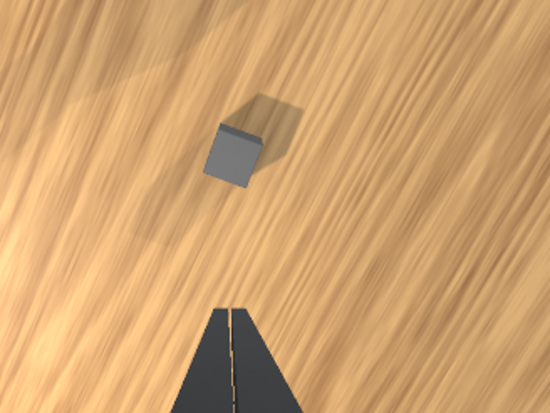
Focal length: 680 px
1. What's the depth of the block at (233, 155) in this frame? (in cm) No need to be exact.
The distance between the lens and the block at (233, 155) is 39 cm.
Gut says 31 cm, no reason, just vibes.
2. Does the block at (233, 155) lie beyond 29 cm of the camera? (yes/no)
yes
